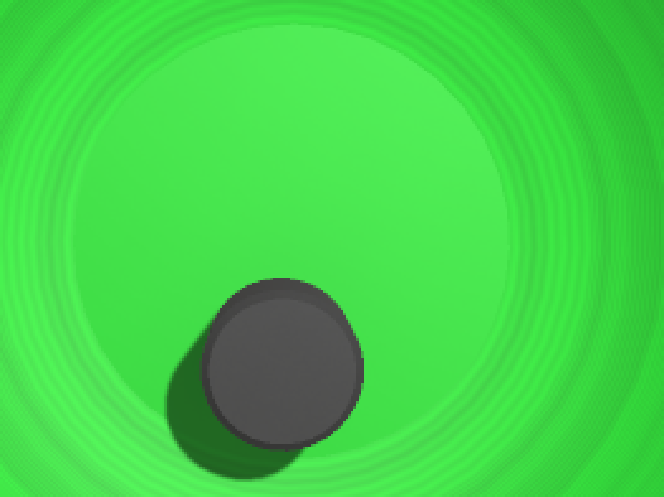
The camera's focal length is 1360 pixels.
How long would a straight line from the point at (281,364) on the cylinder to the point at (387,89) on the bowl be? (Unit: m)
0.057
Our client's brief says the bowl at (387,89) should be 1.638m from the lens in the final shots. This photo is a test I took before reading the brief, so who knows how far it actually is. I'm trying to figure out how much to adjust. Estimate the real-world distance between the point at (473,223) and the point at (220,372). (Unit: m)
0.058
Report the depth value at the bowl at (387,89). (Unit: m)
0.252
